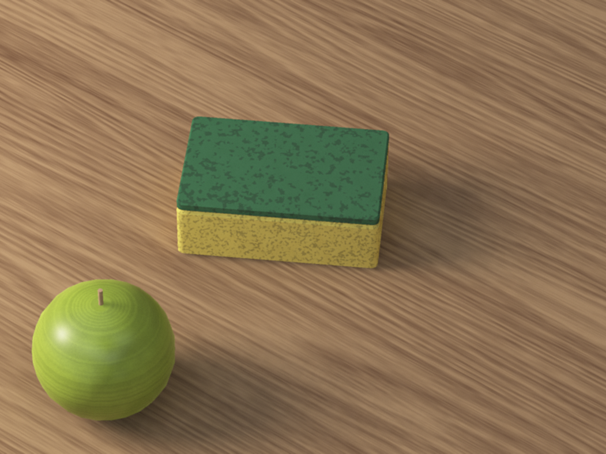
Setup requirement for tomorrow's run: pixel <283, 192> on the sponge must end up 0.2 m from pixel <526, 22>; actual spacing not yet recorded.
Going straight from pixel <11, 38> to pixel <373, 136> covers 0.26 m.
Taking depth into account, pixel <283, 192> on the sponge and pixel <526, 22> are 0.25 m apart.
